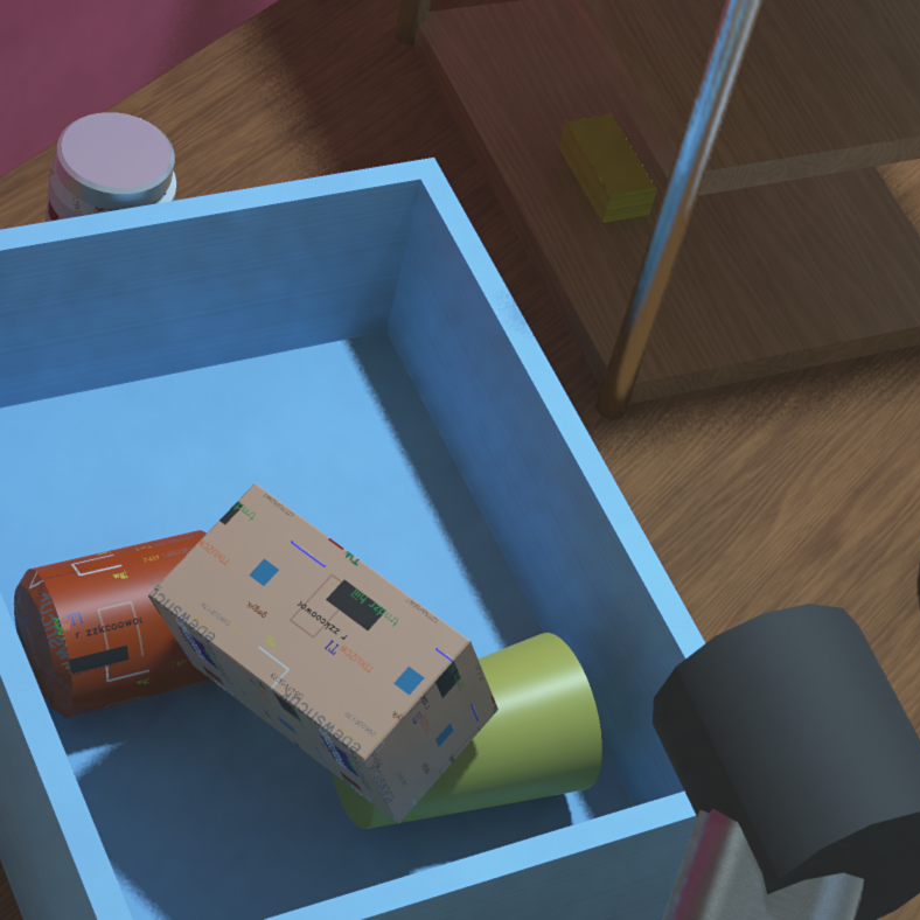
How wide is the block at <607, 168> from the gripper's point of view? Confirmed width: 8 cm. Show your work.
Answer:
Real size = 8.0 cm (as stated)
So the width is 8.0 cm.
